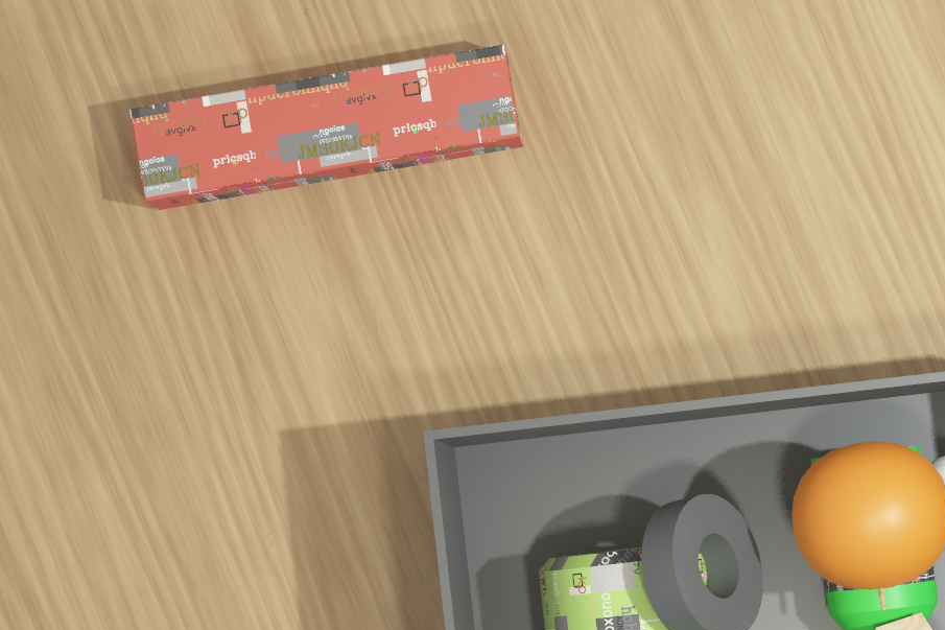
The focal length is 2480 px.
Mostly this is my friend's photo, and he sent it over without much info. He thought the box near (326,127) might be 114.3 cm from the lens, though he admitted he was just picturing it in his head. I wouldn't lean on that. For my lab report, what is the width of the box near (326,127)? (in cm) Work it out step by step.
Depth ~ 126.8 cm
Opposite edges: (317, 76), (335, 179)
Span in pixels = sqrt((335 - 317)**2 + (179 - 76)**2) = 105 px
Real span = depth * span in pixels / focal length = 126.8 * 105 / 2480 = 5.4 cm
